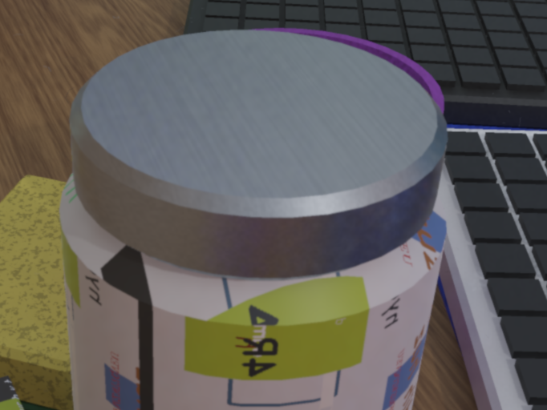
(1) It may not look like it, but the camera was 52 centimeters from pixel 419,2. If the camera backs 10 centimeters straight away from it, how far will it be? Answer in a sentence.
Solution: That comes to 62 centimeters.
